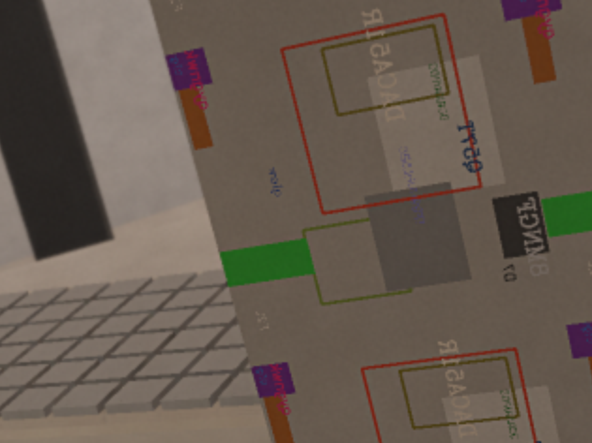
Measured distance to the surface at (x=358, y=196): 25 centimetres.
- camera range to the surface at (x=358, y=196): 25 centimetres.
